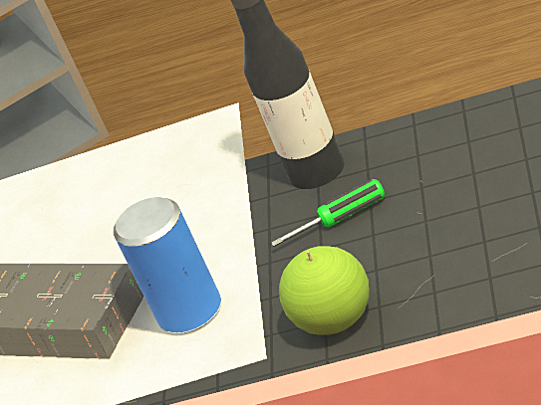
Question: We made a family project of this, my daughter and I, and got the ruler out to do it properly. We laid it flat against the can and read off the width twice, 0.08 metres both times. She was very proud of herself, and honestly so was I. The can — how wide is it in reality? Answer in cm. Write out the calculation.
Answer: True size = 8.0 cm (from the question)
Answer: 8.0 cm
